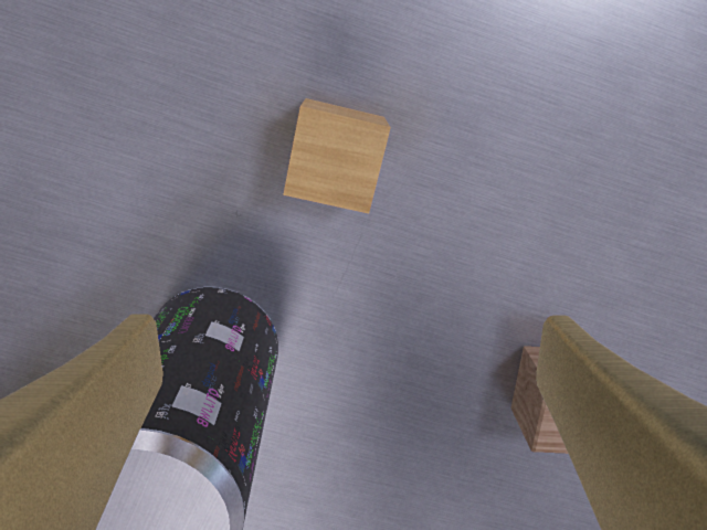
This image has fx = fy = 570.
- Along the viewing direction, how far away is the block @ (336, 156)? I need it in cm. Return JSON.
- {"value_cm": 23}
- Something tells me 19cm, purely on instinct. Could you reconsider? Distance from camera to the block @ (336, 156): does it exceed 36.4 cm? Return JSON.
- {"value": false}
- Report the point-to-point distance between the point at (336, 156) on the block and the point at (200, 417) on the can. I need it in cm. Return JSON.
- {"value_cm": 11.2}
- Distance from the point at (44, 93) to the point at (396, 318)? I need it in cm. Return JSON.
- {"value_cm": 19.5}
